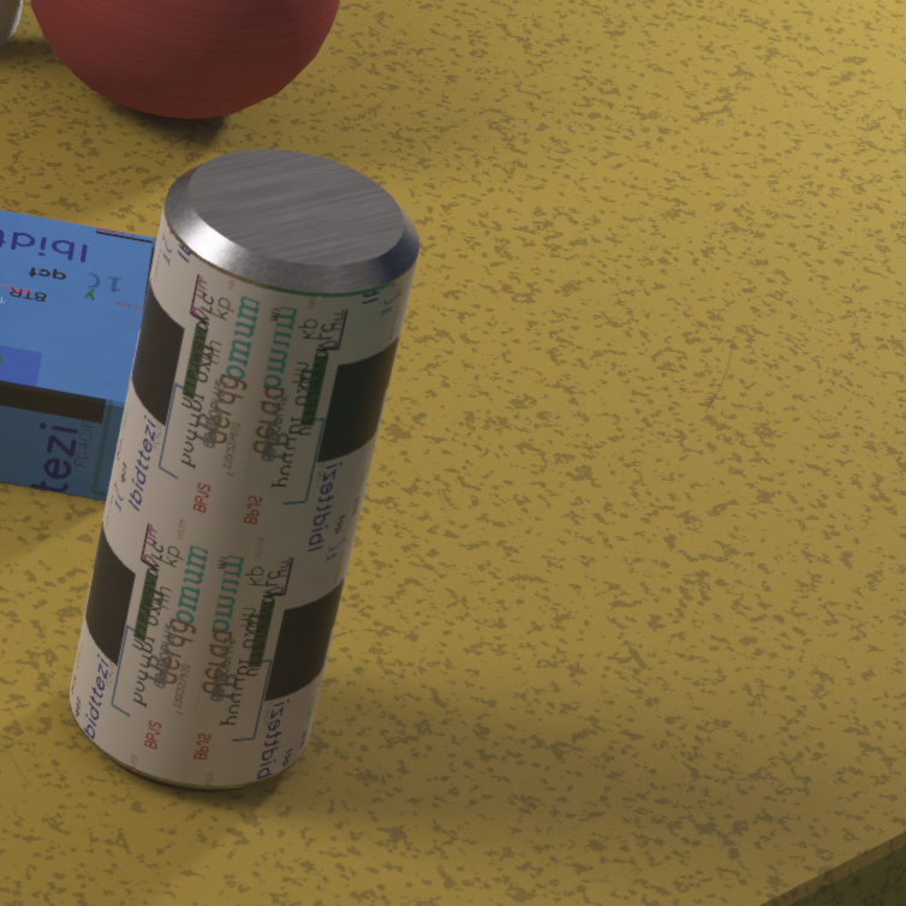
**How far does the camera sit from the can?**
106.4 centimetres

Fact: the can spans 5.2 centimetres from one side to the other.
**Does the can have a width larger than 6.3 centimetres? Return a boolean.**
false

